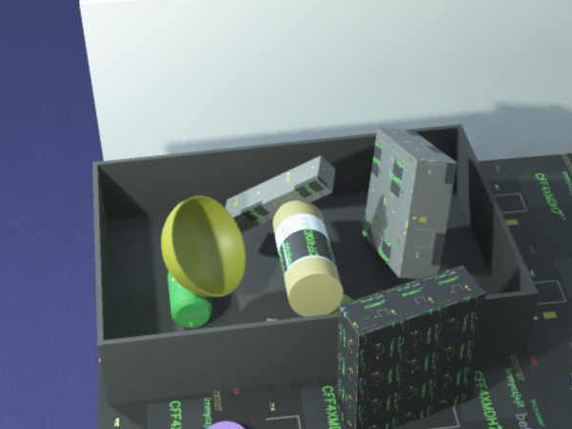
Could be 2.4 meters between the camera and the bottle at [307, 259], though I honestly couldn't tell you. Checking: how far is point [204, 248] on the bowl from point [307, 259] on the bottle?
The distance is about 0.2 meters.
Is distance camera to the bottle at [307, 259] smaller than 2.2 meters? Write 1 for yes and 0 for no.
1
